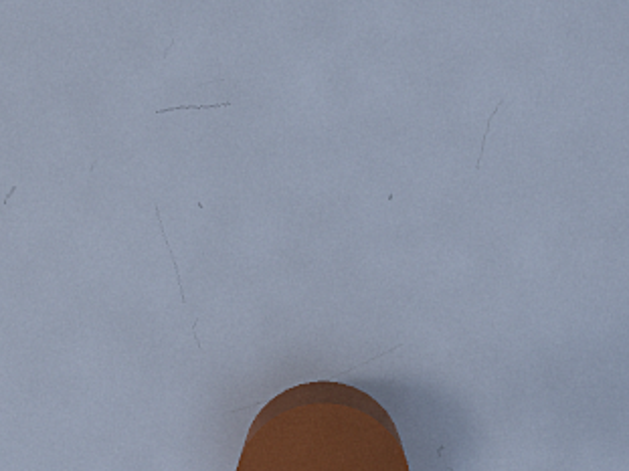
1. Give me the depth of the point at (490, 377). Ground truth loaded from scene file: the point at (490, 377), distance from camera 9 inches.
9 inches
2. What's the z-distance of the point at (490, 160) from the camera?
roughly 9 inches
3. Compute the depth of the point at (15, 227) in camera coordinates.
roughly 9 inches
